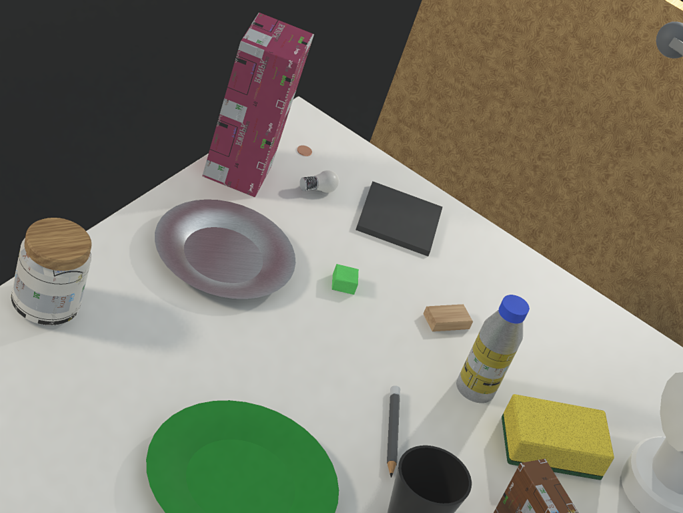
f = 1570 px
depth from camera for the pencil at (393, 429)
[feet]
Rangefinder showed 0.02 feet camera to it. I think there's been a mix-up: it looks like 5.4 feet, not 0.02 feet.
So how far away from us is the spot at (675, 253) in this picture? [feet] 7.3 feet.
